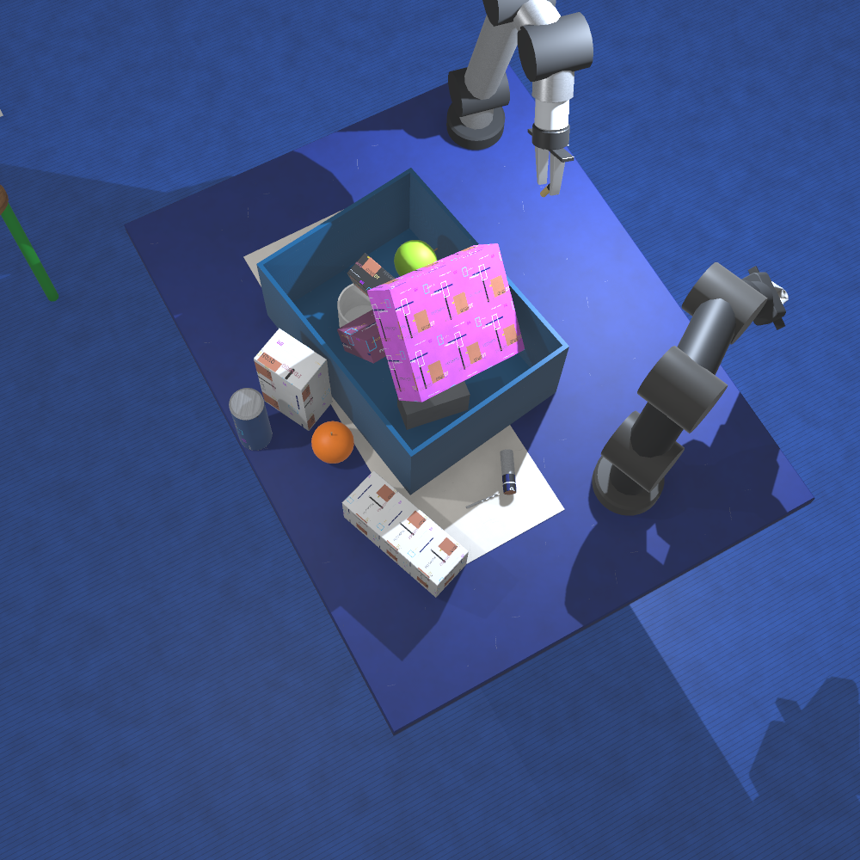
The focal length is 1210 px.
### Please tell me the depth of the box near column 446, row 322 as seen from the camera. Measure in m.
1.79m

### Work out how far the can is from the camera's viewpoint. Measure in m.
1.82m

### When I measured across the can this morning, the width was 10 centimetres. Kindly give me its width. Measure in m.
0.1m

